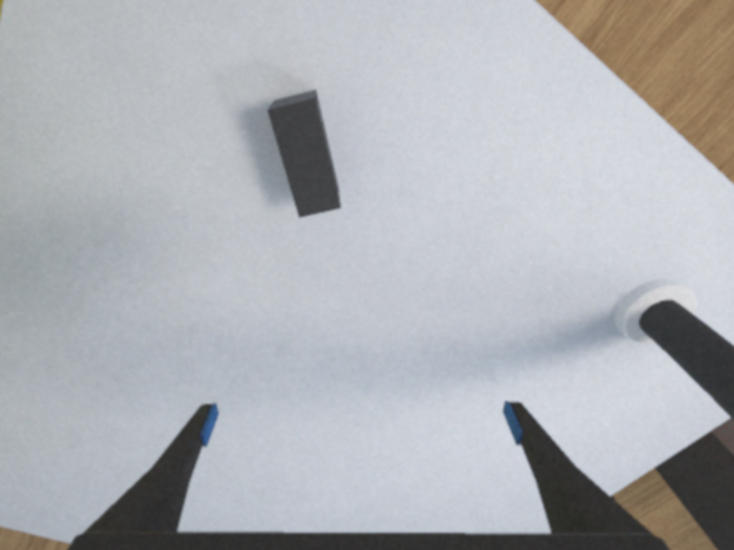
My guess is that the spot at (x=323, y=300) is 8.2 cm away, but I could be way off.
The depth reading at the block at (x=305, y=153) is 37.6 cm.
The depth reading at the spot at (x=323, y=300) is 52.5 cm.
